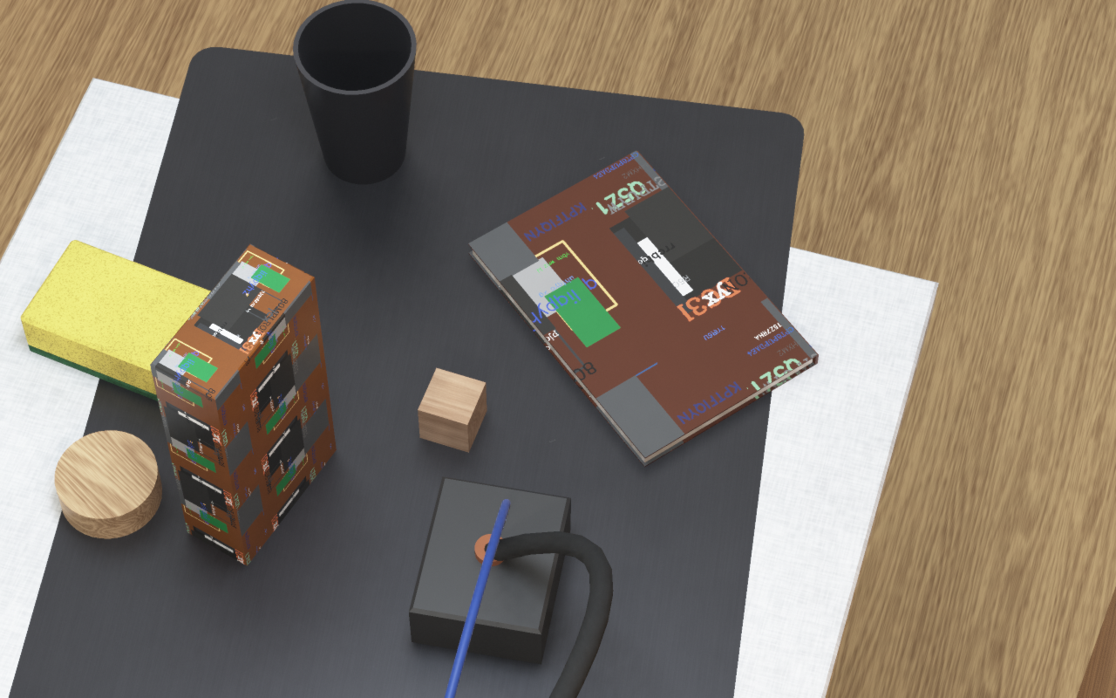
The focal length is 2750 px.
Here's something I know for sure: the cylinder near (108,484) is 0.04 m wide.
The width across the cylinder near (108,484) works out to 0.04 m.
